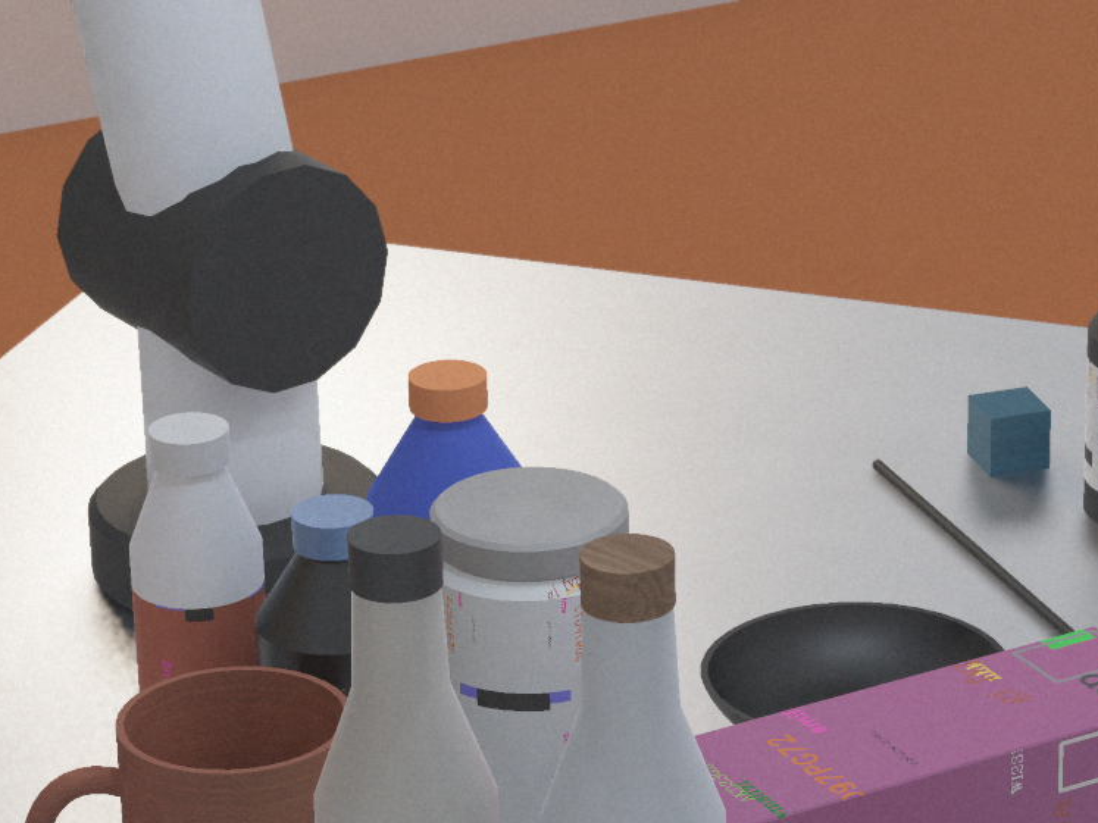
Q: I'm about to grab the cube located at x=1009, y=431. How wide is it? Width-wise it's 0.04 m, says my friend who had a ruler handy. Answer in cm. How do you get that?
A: Physical span = 4.0 cm (as stated)
Answer: 4.0 cm
